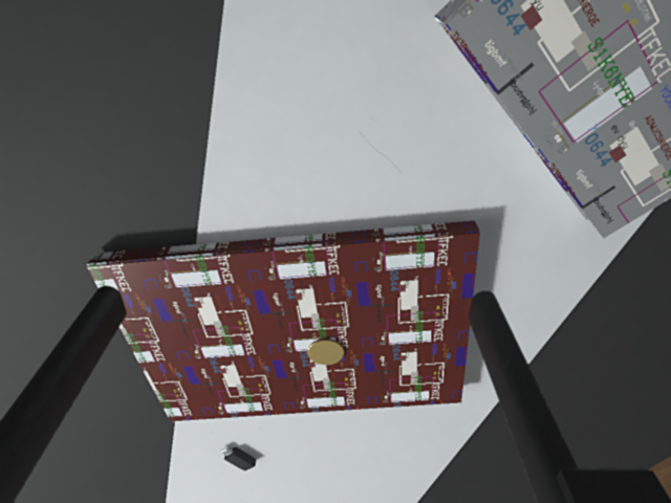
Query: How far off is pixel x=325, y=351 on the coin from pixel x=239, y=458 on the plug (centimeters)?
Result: 14.8 cm
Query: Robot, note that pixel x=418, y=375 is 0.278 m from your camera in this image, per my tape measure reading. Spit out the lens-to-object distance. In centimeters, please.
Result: 27.8 cm
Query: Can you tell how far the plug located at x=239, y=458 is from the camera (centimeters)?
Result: 34 cm
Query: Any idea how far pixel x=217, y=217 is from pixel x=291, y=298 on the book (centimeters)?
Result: 5.9 cm
